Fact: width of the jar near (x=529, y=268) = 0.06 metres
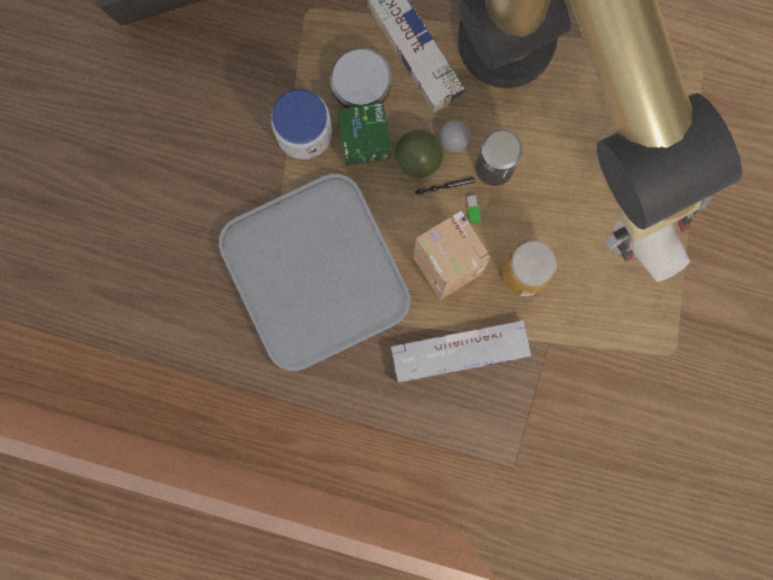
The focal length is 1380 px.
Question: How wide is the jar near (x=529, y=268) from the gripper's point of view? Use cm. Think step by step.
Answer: Real size: about 6.0 cm (your figure)
There's nothing to calculate: the width is 6.0 cm.
